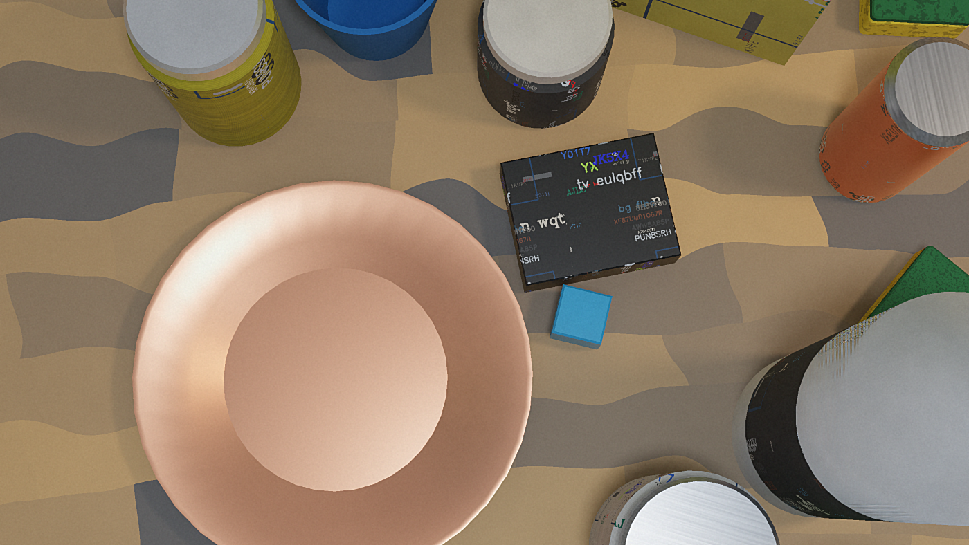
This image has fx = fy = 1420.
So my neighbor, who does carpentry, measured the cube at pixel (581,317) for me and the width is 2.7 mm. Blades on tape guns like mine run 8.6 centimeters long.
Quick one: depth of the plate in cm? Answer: about 76.2 centimeters
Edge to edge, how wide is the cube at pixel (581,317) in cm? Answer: I think there's been a mix-up: it looks like 2.7 centimeters, not 2.7 mm.
